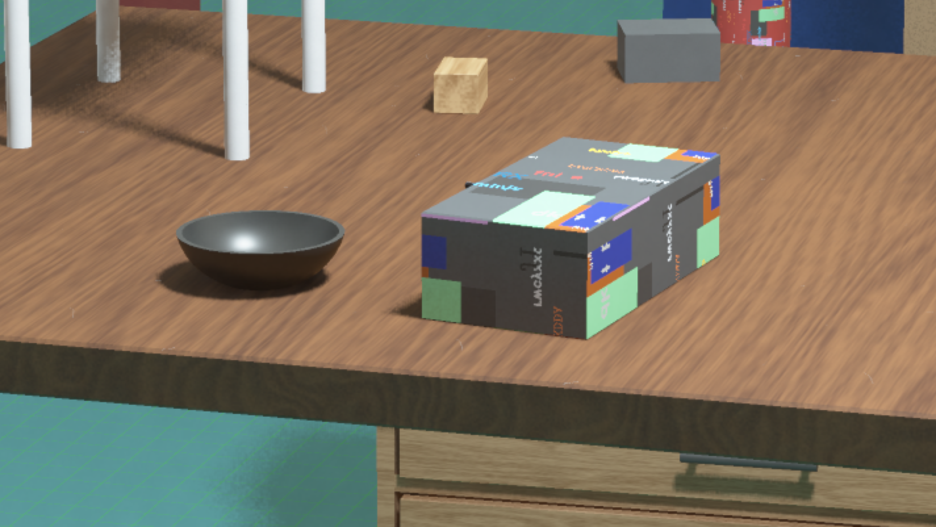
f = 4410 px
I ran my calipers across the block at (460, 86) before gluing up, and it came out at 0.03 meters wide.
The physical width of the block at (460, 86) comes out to 0.03 meters.
